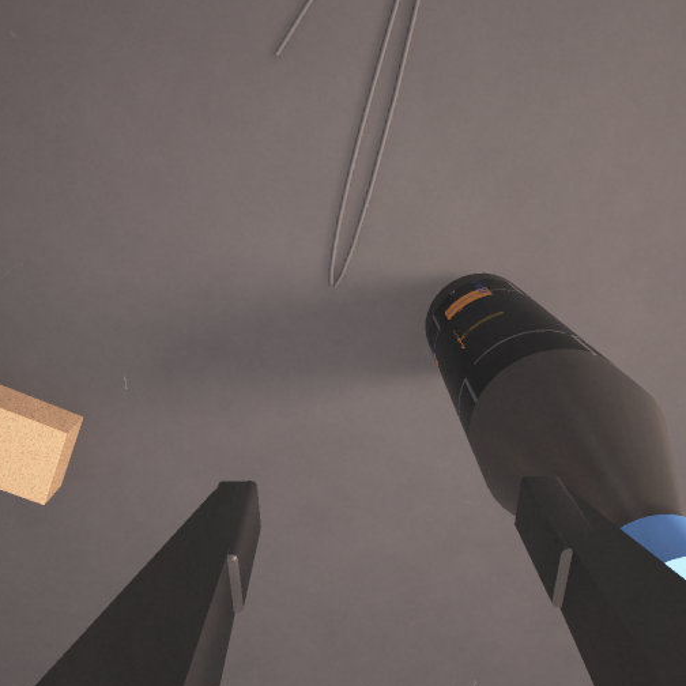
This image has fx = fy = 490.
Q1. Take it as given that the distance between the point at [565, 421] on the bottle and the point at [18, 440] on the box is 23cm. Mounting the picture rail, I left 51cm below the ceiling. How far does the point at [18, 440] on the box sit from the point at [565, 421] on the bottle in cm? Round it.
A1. 23cm

